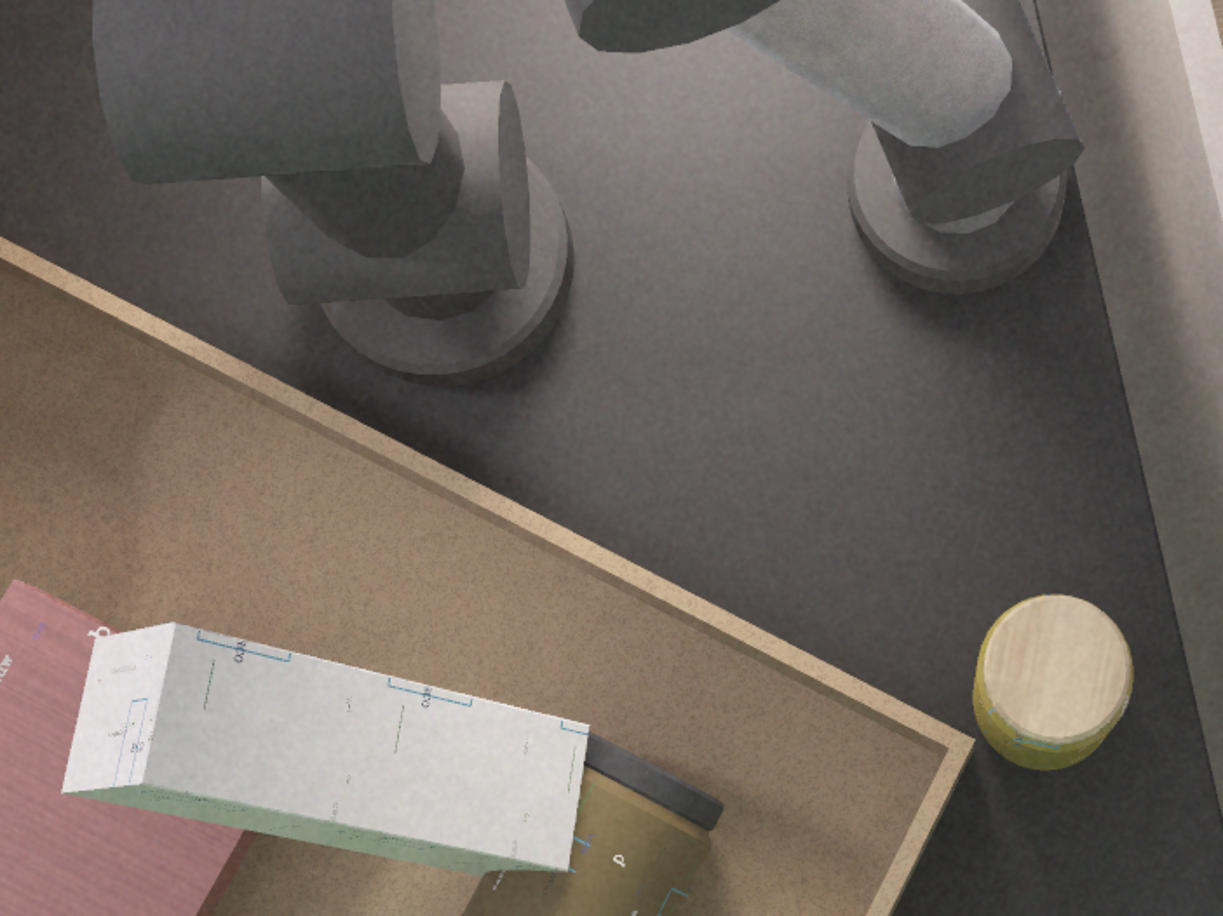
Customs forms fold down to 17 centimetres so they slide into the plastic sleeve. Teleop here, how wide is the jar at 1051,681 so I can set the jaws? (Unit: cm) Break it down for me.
Depth ≈ 115.0 cm
Endpoints: (986, 634), (1110, 727)
Apparent span = √((1110 - 986)² + (727 - 634)²) = 155 px
Focal length ≈ 2600 px
Real span = depth × apparent span / focal length = 115.0 × 155 / 2600 = 6.9 cm
